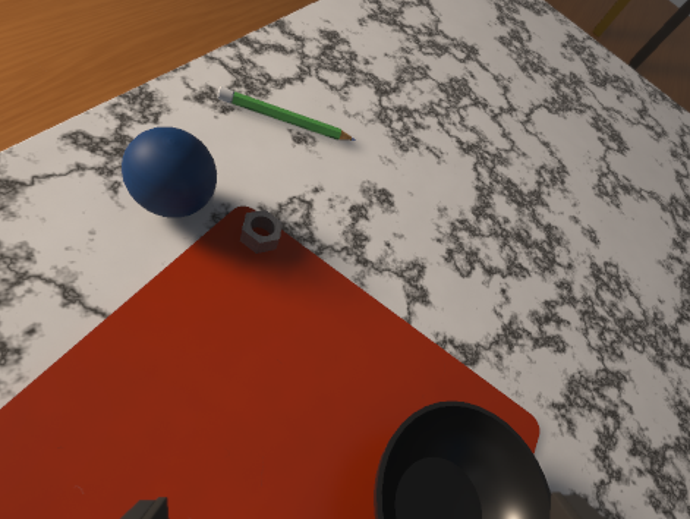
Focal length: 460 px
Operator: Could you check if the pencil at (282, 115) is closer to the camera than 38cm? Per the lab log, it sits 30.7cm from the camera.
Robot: Yes.
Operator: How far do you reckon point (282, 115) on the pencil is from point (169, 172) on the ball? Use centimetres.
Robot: 11.6
